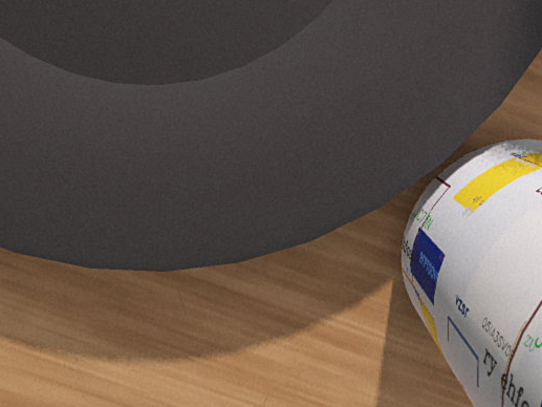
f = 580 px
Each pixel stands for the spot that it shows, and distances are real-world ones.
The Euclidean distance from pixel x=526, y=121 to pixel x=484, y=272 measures 0.08 m.
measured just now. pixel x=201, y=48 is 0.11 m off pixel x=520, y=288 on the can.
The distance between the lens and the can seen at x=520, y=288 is 0.11 m.
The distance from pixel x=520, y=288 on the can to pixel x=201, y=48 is 0.11 m.
